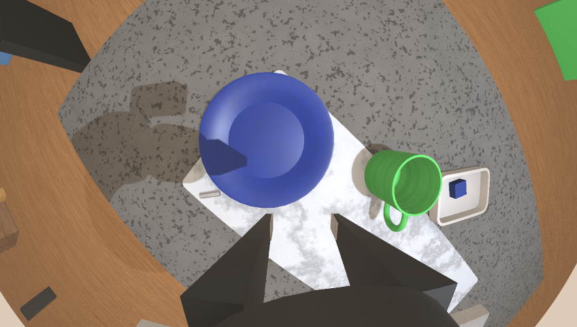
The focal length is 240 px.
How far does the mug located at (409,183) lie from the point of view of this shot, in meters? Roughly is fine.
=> 0.36
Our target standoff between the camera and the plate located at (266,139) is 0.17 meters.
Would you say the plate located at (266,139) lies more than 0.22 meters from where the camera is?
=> Yep
